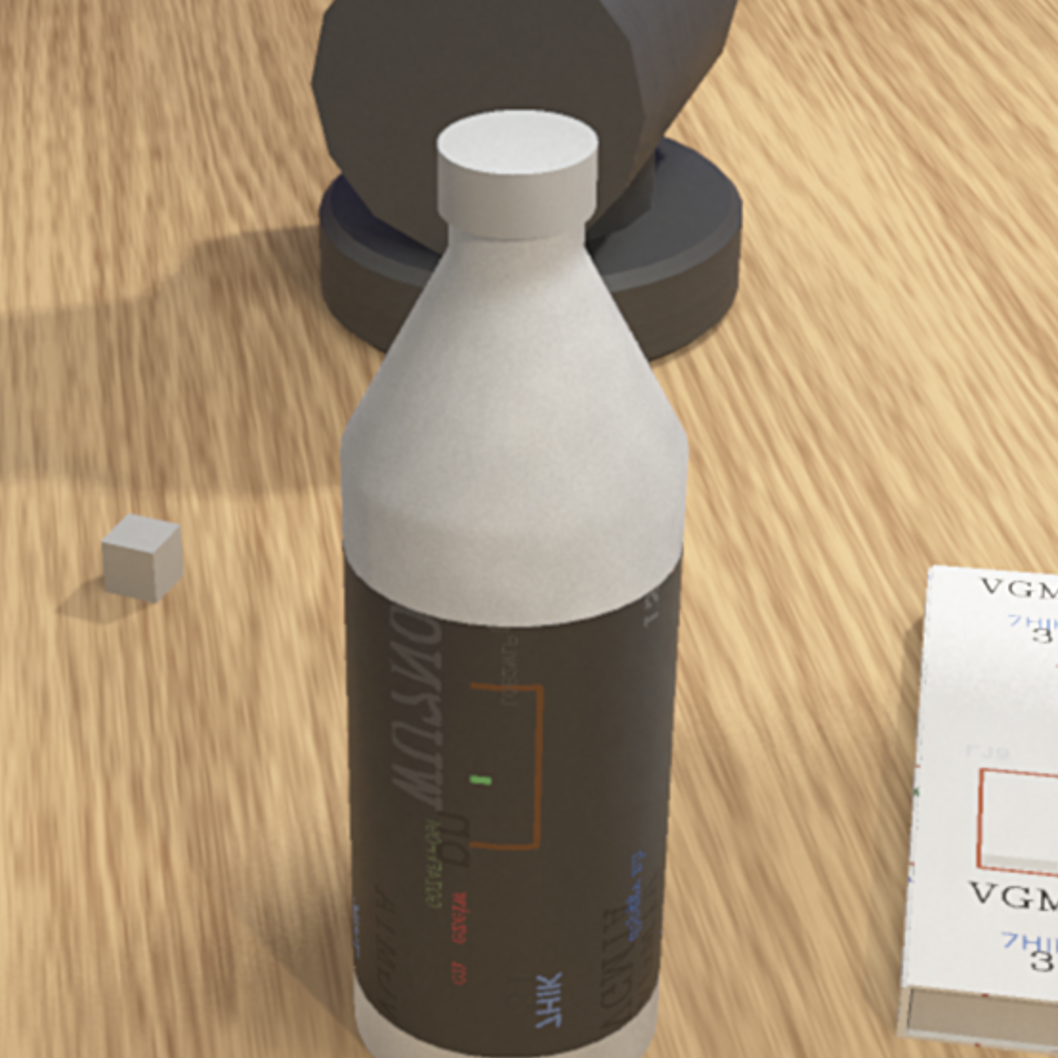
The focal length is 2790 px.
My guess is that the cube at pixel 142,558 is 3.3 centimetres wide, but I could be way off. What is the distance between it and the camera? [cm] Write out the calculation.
Actual size ≈ 2.4 cm
Opposite edges: (102, 549), (182, 567)
Apparent size = √((182 - 102)² + (567 - 549)²) = 82 px
Depth = focal length × actual size / apparent size = 2790 × 2.4 / 82 = 81.7 cm
